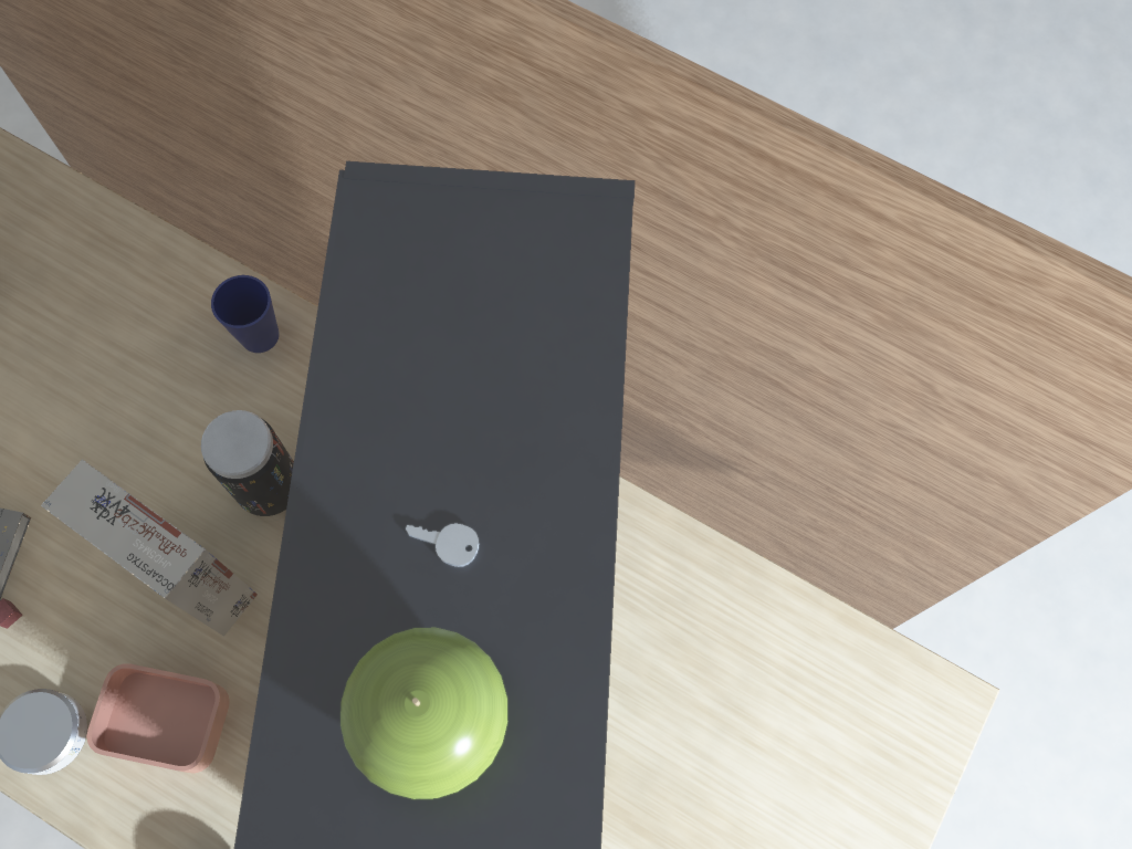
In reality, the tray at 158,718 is 9.5 centimeters wide.
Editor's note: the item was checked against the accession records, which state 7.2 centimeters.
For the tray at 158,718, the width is 7.2 centimeters.
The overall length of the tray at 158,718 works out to 10.1 centimeters.
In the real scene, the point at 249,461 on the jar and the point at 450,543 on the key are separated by 44.2 centimeters, point to point.
